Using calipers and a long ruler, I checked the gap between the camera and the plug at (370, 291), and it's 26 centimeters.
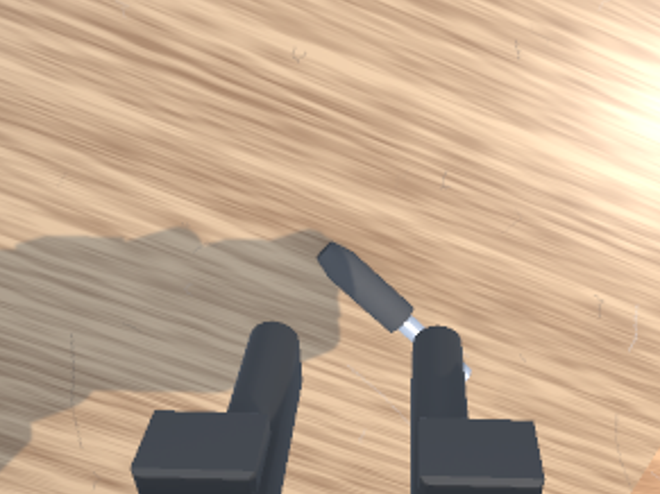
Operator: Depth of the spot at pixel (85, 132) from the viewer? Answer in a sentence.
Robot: In camera coordinates, the spot at pixel (85, 132) has a depth of 26.6 centimeters.
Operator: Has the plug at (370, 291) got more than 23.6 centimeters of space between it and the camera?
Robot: Yes.
